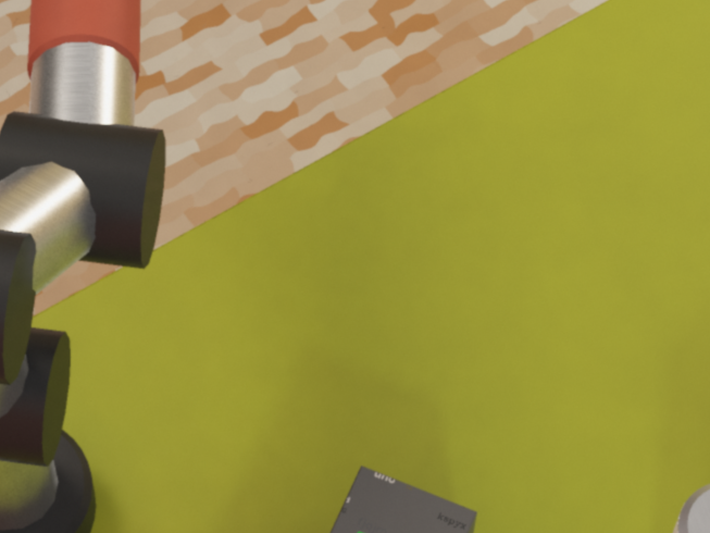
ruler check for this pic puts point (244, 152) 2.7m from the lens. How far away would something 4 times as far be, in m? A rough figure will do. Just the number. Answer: 10.8
